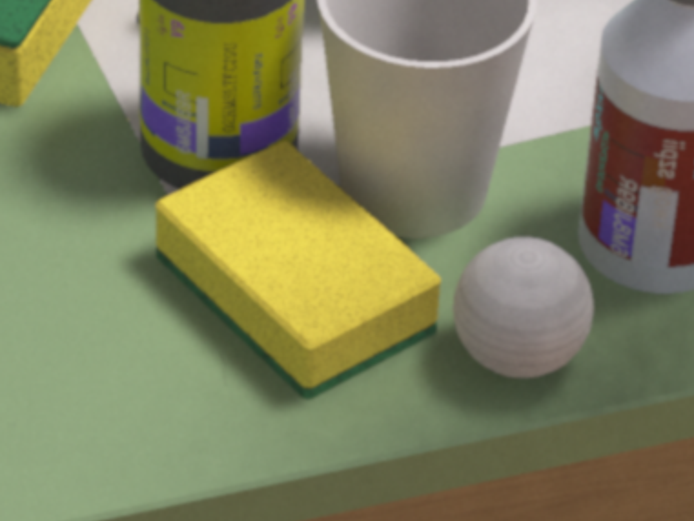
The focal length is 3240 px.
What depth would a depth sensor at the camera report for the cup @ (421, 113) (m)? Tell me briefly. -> 1.32 m, roughly.
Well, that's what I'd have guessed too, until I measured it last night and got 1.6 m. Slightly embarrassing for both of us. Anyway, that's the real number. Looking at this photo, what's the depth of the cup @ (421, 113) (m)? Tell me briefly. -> 1.6 m, as you mentioned.
